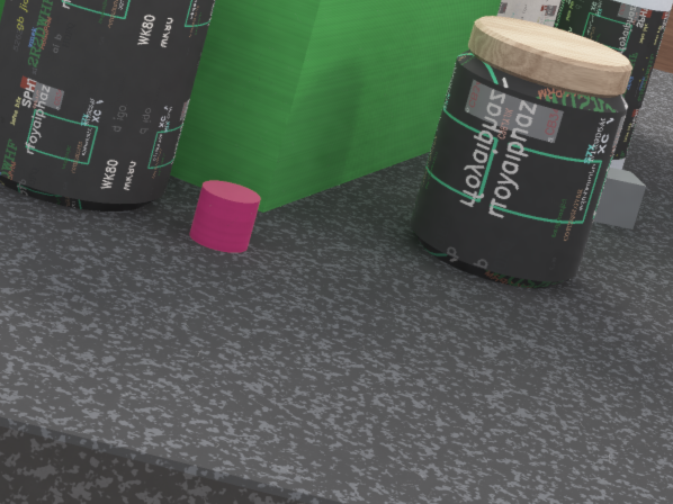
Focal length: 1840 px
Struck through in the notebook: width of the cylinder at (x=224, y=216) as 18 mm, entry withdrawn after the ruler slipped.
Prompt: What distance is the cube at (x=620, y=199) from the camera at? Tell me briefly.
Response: It's 972 mm away.

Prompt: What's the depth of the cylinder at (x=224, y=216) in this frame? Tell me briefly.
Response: About 762 mm from the camera.

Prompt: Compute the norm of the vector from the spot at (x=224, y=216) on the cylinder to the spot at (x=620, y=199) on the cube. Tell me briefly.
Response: Looks like 287 mm.

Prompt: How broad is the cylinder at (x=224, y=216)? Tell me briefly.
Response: I'd put it at 25 mm.

